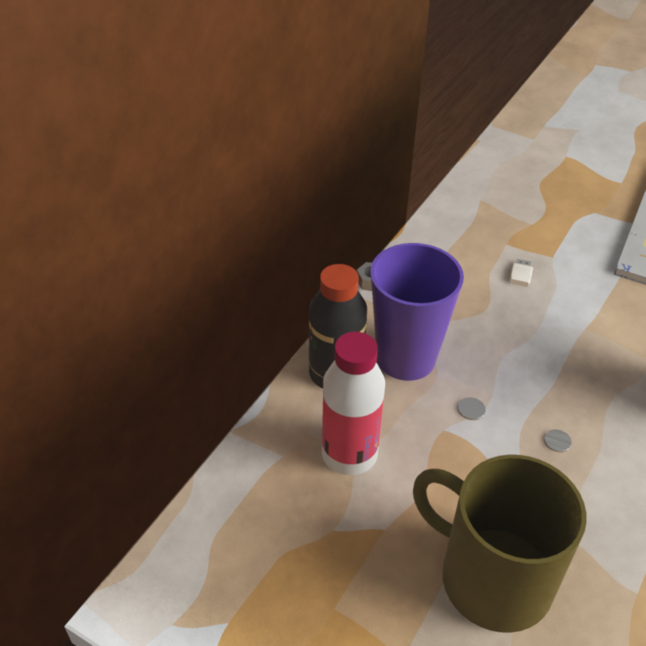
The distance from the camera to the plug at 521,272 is 83.6 centimetres.
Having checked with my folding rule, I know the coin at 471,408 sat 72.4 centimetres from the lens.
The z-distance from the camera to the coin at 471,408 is 72.4 centimetres.
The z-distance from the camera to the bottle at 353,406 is 61.5 centimetres.
